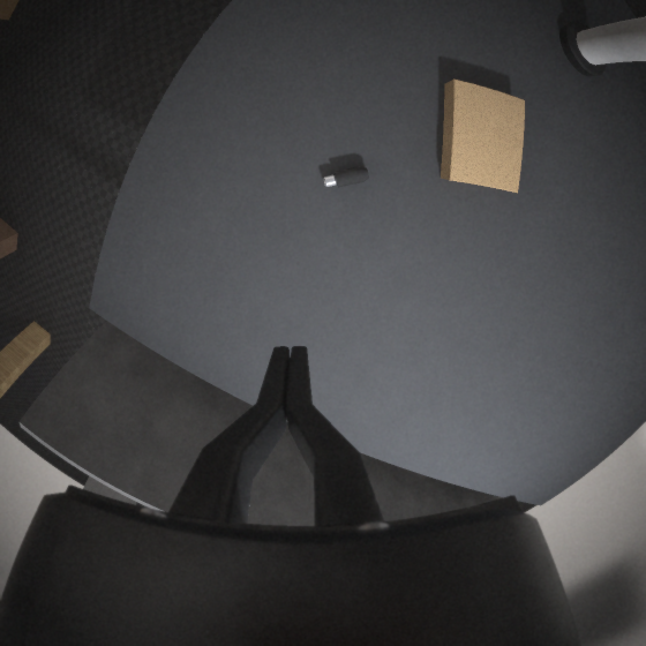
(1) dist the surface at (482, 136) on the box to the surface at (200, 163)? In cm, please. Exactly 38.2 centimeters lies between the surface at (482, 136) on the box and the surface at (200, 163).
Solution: It's 38.2 centimeters.
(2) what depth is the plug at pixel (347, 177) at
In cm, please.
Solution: The camera is 34.2 centimeters from the plug at pixel (347, 177).
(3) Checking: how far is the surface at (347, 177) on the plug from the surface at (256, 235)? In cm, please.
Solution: I get 15.3 centimeters.
